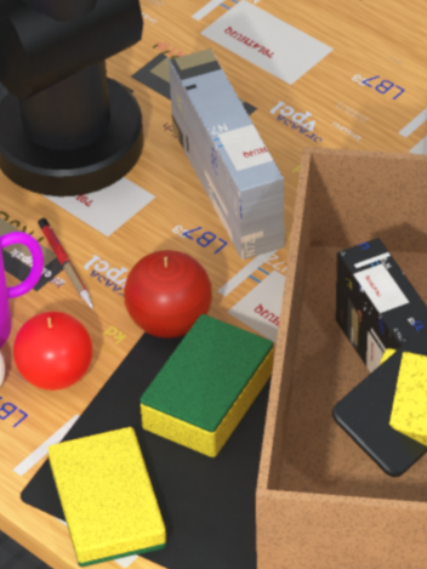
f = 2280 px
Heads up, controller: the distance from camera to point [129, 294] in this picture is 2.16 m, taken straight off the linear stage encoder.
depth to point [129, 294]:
2.16 m
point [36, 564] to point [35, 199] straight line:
1.06 m
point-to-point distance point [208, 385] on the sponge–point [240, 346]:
0.06 m
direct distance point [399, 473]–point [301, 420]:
0.19 m
